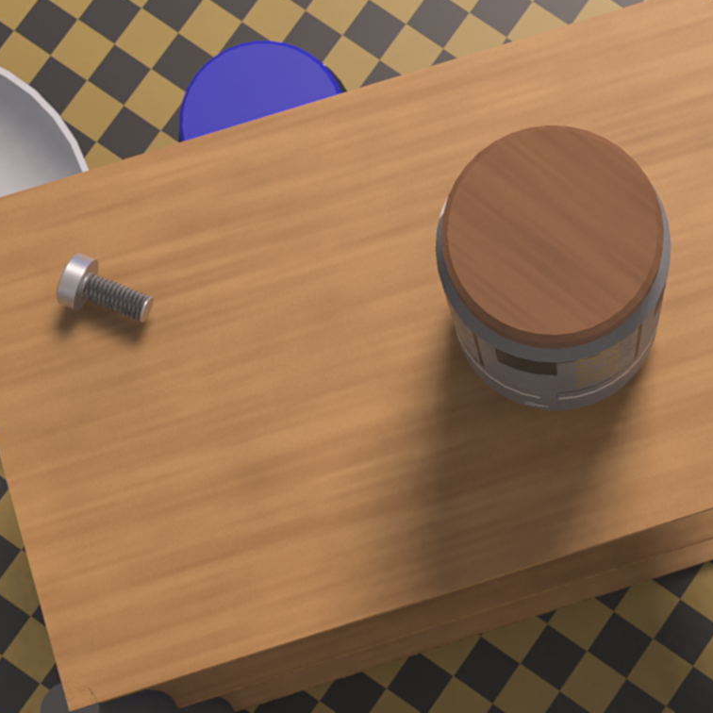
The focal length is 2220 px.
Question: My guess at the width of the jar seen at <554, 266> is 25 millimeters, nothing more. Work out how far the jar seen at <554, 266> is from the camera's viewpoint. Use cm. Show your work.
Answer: Physical span ≈ 7.0 cm
Edges: (447, 299), (668, 233)
Span in pixels = √((668 - 447)² + (299 - 233)²) = 231 px
Depth = focal length × physical span / span in pixels = 2220 × 7.0 / 231 = 67.3 cm
